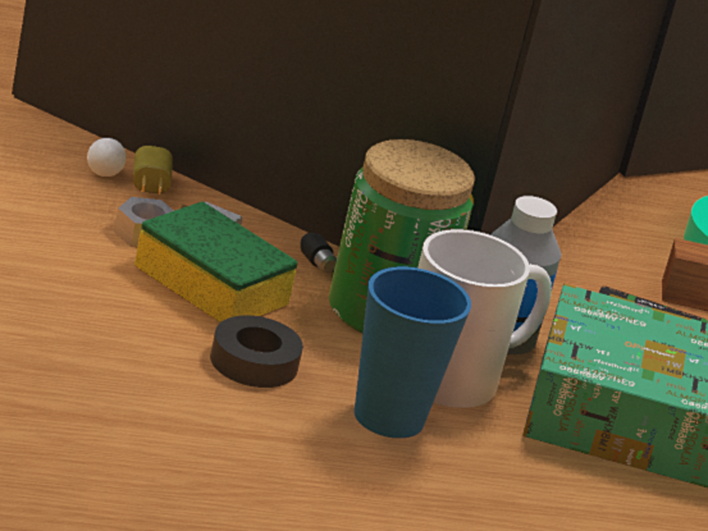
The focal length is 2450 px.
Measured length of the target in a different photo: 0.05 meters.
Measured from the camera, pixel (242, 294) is 1.71 meters away.
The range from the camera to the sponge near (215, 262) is 1.72 meters.
